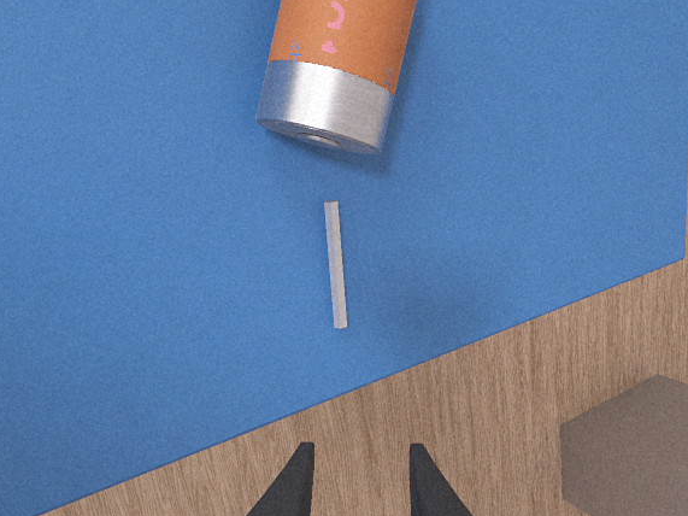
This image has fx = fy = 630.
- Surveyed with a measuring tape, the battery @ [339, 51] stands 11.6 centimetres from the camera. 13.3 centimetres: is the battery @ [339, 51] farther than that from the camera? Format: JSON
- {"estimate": false}
